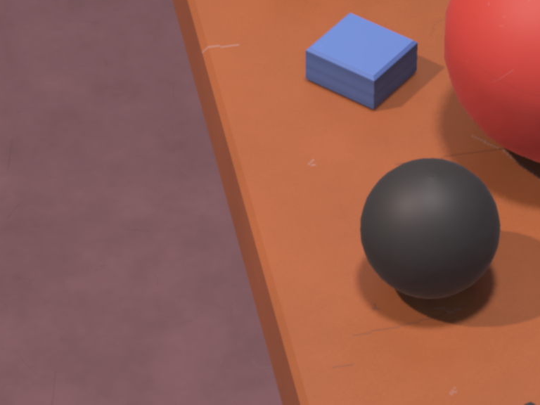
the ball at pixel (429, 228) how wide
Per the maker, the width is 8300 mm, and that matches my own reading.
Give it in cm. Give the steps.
8300 mm can't be right, so I'll go by the picture.
Distance ≈ 78.4 cm
Edges: (360, 228), (500, 228)
Size in the image = 500 - 360 = 140 px
Focal length ≈ 2790 px
Physical size = distance × size in the image / focal length = 78.4 × 140 / 2790 = 3.9 cm
